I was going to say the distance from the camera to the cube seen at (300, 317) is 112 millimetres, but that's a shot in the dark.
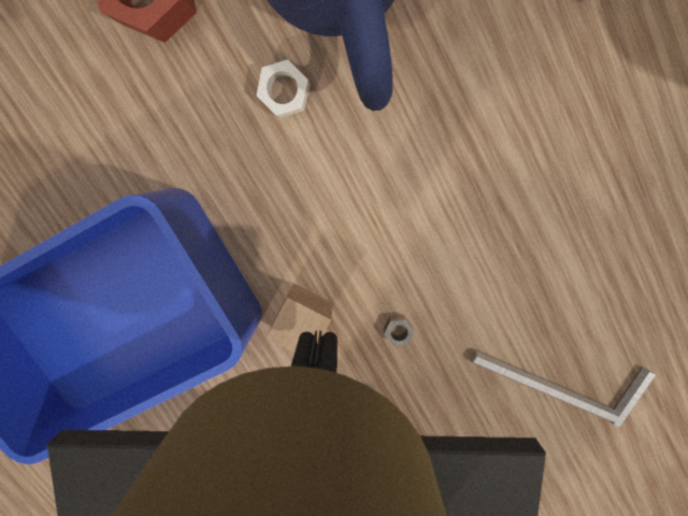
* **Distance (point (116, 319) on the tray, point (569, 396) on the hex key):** 227 millimetres.
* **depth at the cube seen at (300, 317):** 182 millimetres.
